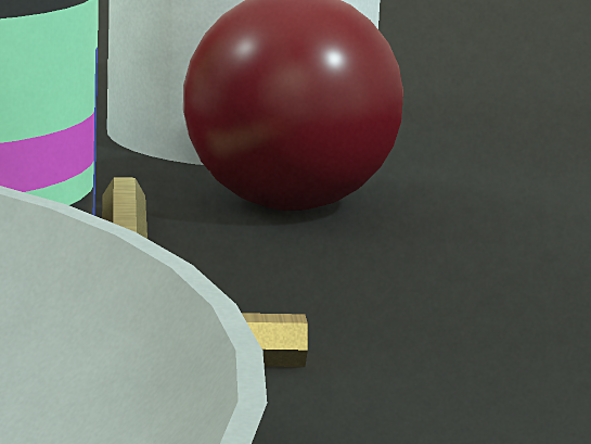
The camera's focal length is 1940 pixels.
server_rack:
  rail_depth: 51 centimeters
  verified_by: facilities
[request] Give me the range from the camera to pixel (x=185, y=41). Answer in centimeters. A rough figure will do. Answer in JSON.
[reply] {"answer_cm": 40}
